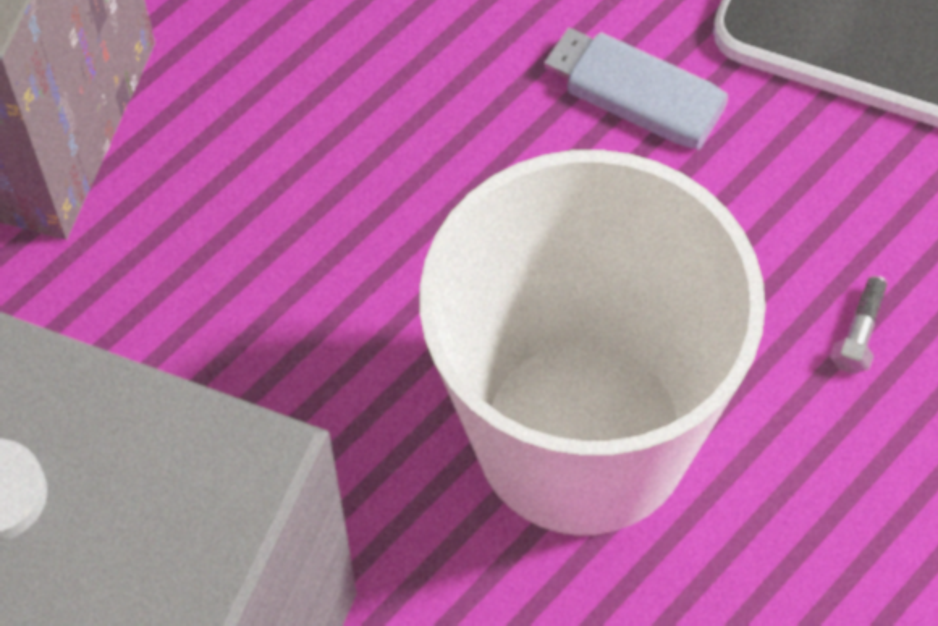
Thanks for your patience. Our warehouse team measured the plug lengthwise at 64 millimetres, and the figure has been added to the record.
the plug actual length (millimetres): 64
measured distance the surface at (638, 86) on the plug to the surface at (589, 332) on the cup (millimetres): 100
